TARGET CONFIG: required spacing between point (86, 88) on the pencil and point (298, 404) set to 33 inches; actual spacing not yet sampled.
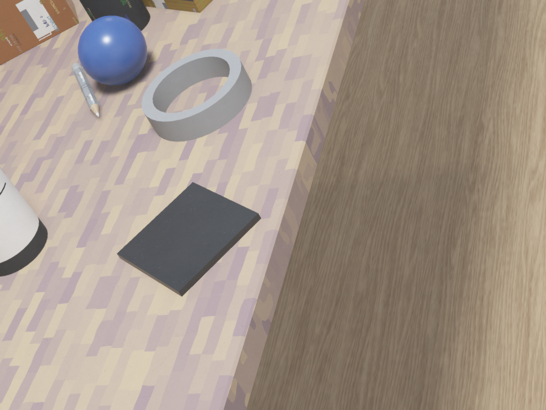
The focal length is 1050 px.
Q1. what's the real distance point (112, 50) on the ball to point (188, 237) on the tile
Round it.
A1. 10 inches

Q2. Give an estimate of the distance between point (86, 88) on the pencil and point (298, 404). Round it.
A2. 38 inches

